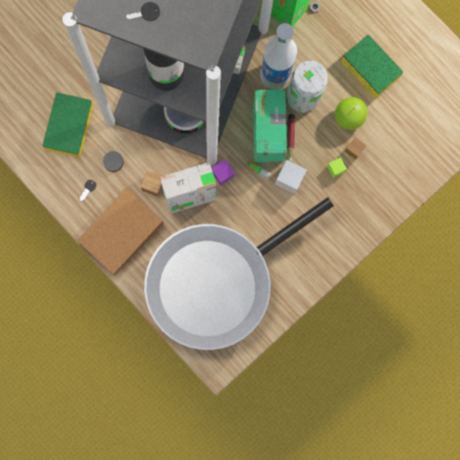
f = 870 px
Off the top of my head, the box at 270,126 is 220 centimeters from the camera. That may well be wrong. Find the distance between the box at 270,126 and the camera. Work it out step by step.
Real size: about 6.0 cm
Opposite edges: (254, 126), (285, 125)
Size in pixels = sqrt((285 - 254)^2 + (126 - 125)^2) = 31 px
Distance = focal length * real size / size in pixels = 870 * 6.0 / 31 = 168.4 cm
